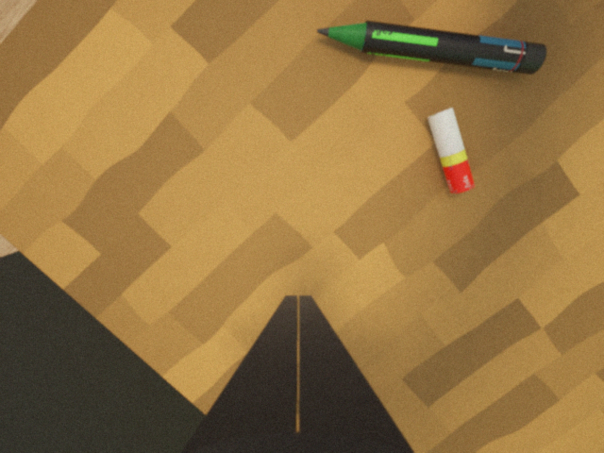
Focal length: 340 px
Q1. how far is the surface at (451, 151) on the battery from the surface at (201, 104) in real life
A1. 15.3 centimeters

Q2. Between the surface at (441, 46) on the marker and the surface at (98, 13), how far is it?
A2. 19.5 centimeters

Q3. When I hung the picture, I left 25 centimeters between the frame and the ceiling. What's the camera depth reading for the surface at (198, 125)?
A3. 20.8 centimeters

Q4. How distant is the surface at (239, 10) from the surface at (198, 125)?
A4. 6.9 centimeters

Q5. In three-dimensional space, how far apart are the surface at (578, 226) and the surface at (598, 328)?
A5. 8.1 centimeters

